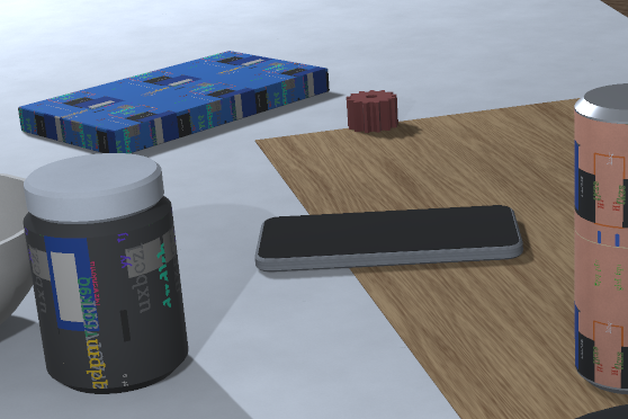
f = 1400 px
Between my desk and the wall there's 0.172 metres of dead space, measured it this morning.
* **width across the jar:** 0.067 metres
